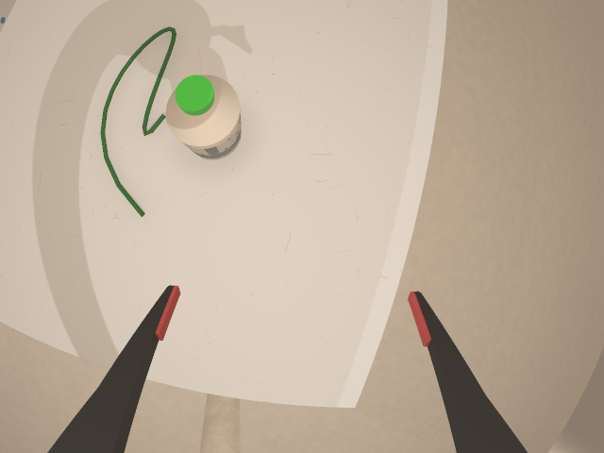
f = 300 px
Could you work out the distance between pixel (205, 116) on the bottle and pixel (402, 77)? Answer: 30.8 cm
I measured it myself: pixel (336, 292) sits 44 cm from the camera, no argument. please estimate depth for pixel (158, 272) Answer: 38.9 cm
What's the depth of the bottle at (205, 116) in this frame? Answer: 24.5 cm
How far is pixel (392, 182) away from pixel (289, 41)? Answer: 26.3 cm
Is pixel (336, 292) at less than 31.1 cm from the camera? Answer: no
